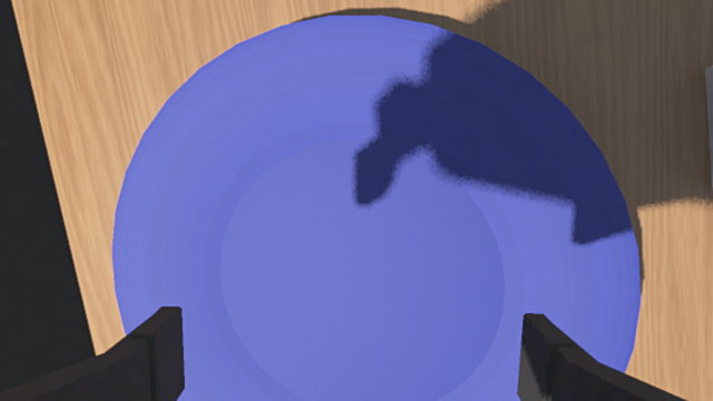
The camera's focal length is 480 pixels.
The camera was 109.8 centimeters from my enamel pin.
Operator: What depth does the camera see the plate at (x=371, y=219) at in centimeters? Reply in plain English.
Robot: The plate at (x=371, y=219) sits about 23.5 centimeters away.
